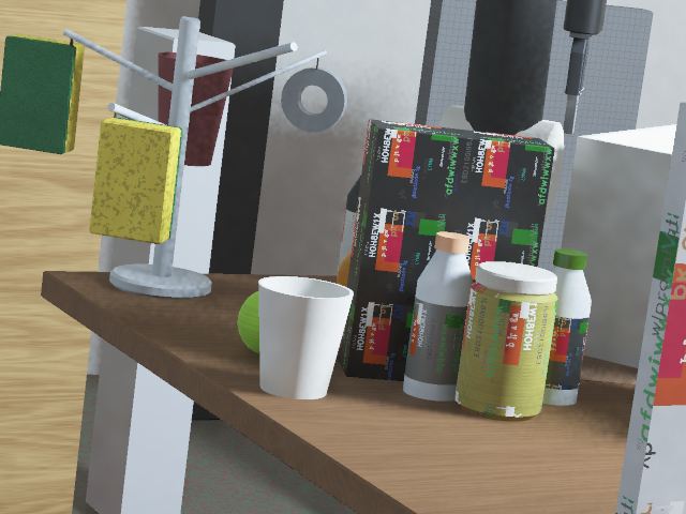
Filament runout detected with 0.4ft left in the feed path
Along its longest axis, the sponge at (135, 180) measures 0.4ft.
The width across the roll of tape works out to 0.2ft.
